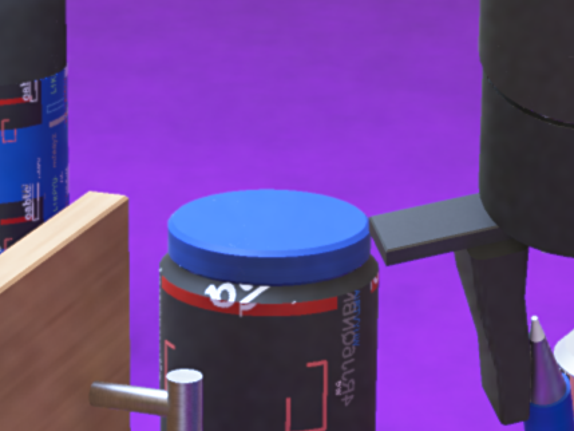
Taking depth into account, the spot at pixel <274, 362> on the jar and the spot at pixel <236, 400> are 0.9 inches apart.
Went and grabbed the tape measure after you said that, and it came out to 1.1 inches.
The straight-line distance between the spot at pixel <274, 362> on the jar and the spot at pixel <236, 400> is 1.1 inches.
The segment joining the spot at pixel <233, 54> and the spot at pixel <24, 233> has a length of 30.2 inches.
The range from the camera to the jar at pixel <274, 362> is 51.1 inches.
